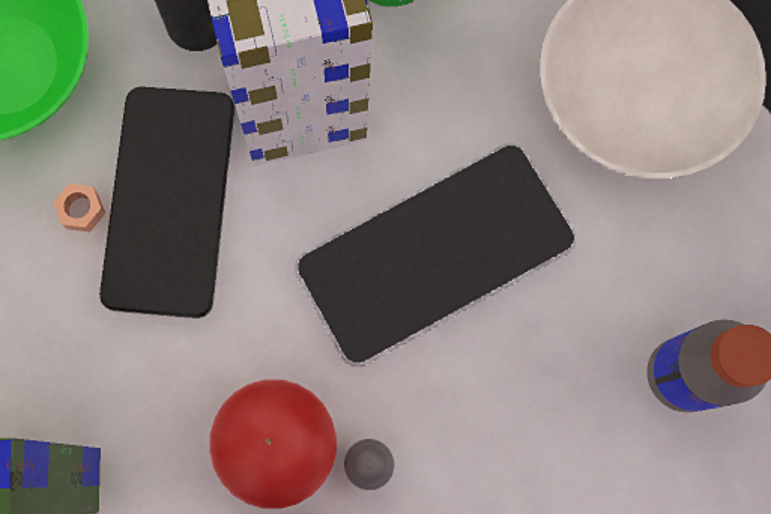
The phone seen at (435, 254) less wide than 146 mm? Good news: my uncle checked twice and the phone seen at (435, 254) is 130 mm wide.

Yes.

